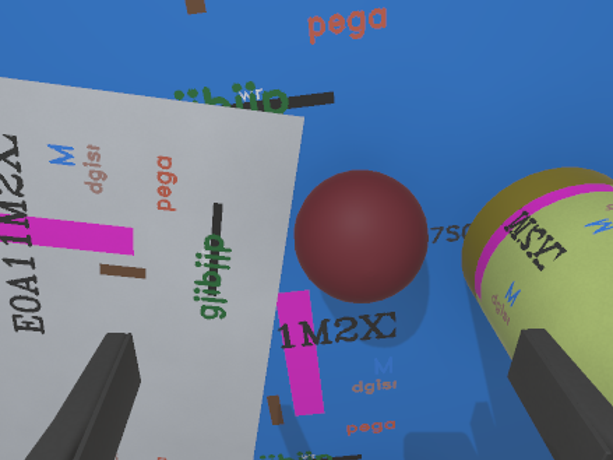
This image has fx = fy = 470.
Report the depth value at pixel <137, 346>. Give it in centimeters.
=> 19.8
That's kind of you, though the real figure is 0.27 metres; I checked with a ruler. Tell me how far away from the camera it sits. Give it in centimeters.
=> 27
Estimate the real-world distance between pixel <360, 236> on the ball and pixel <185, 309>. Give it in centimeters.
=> 12.7
